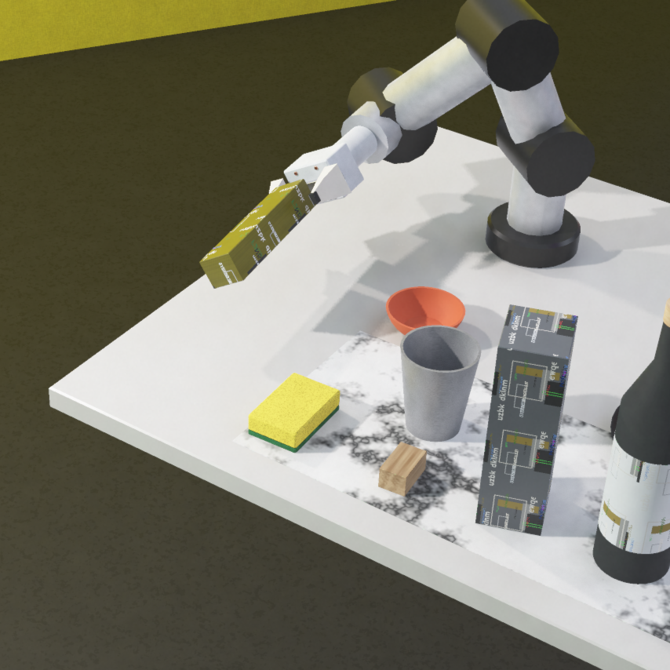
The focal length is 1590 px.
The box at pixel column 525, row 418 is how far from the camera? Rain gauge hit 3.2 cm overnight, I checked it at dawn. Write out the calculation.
Physical size ≈ 6.8 cm
Edges: (489, 414), (560, 425)
Apparent size = √((560 − 489)² + (425 − 414)²) = 72 px
Depth = focal length × physical size / apparent size = 1590 × 6.8 / 72 = 150.2 cm
